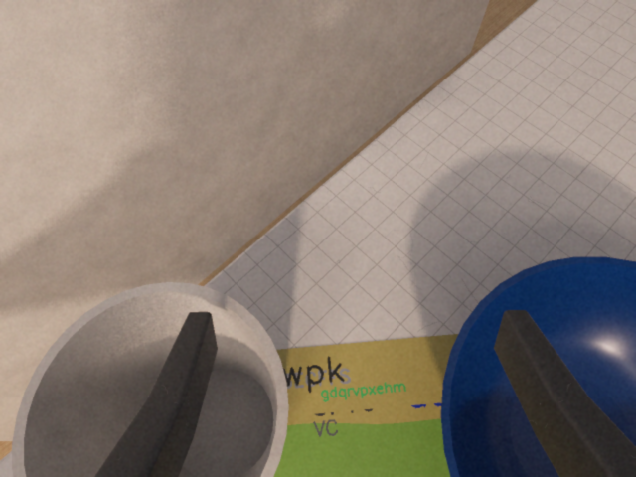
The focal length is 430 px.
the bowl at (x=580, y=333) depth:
0.197 m
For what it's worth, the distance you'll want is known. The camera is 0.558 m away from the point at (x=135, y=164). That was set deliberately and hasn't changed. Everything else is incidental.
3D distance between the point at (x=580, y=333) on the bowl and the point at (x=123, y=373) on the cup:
0.195 m
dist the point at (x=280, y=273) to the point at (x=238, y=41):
0.423 m
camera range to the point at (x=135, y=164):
0.558 m
